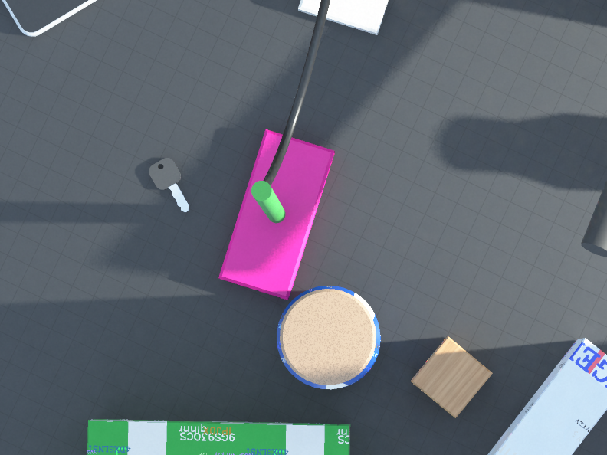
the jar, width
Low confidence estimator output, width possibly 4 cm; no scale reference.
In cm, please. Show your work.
Depth ≈ 200.3 cm
Edges: (277, 337), (379, 337)
Apparent size = 379 - 277 = 102 px
Focal length ≈ 3010 px
Real size = depth · apparent size / focal length = 200.3 · 102 / 3010 = 6.8 cm
